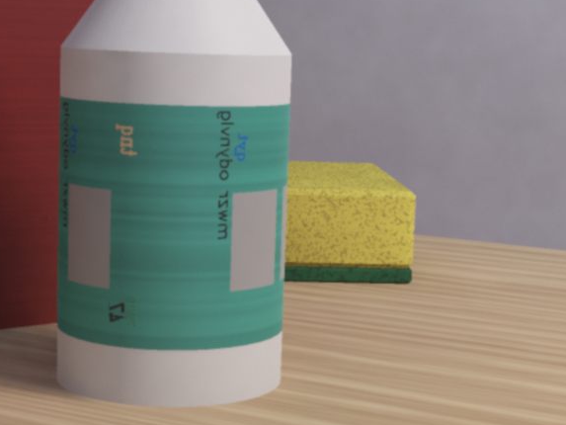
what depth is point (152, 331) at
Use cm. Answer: 35.6cm
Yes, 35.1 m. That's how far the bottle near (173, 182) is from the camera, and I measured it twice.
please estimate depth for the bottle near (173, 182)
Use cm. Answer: Roughly 35.1cm. The 35.1 m figure must have the wrong number or unit.
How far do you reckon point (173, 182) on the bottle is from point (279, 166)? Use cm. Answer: 3.3cm
